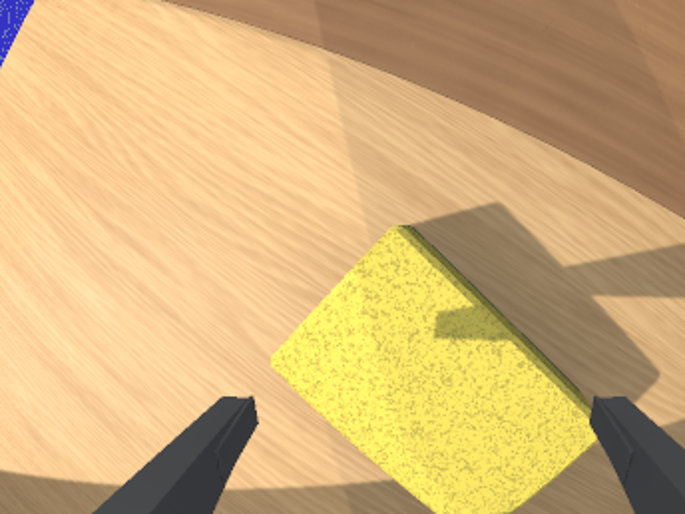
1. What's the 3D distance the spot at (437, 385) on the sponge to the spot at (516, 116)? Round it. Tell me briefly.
Approximately 10 centimeters.
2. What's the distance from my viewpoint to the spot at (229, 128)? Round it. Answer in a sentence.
It's roughly 19 centimeters from the lens.
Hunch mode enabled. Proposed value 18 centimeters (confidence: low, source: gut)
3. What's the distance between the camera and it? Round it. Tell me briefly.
19 centimeters, roughly.
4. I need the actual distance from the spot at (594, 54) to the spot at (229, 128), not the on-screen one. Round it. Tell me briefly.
About 15 centimeters, straight-line.
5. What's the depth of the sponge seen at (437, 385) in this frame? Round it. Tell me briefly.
Around 14 centimeters.
